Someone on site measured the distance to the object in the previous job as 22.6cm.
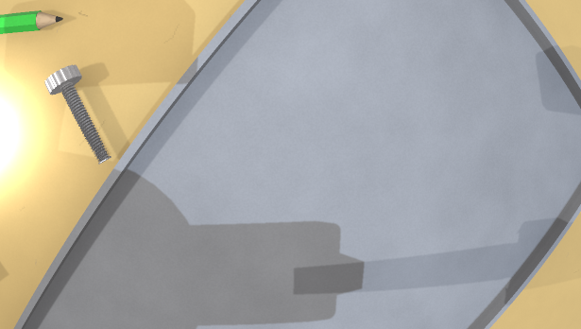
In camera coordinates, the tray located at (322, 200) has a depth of 15.5cm.
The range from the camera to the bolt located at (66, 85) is 12.9cm.
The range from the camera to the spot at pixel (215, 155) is 14.7cm.
